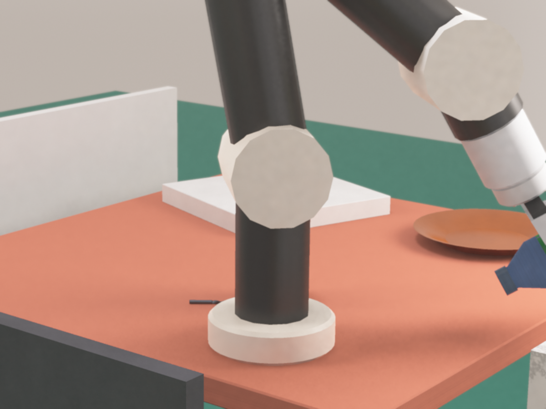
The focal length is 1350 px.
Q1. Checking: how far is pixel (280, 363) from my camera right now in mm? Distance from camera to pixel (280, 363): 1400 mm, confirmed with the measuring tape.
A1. 1400 mm.

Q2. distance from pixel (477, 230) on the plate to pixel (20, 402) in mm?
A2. 925 mm.

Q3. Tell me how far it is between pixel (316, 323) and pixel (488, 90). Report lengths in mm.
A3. 301 mm.

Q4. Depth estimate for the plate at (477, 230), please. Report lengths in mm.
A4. 1906 mm.

